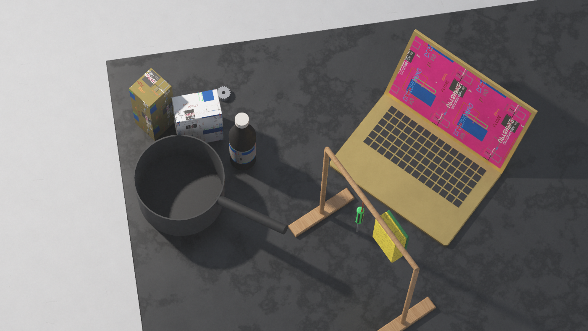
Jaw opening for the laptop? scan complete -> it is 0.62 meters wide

0.62 meters.

